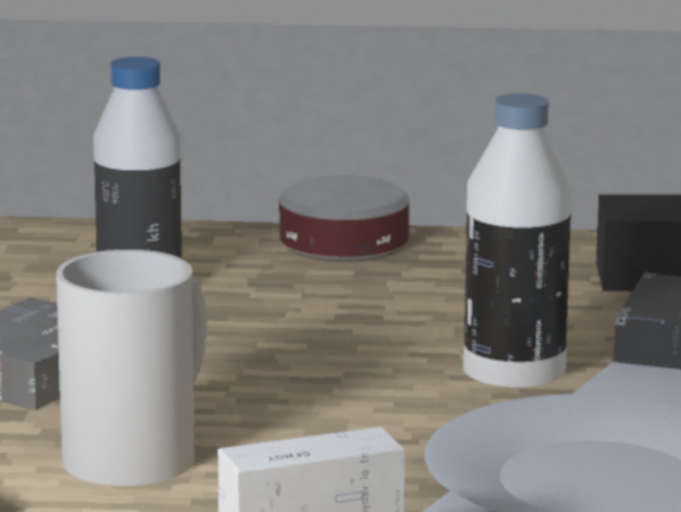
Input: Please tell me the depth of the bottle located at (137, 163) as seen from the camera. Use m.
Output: 1.76
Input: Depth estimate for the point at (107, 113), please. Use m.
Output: 1.77
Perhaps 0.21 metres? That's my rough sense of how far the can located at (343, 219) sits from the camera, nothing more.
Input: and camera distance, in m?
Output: 1.86
